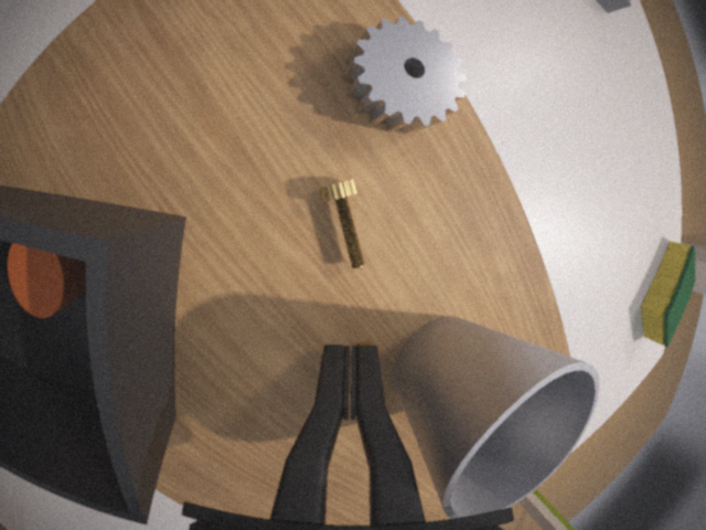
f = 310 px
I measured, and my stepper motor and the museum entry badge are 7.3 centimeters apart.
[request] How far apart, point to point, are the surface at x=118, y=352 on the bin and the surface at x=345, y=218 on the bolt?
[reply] The distance is about 9.3 centimeters.
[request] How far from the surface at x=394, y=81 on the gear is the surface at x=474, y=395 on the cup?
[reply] I'd say 11.7 centimeters.
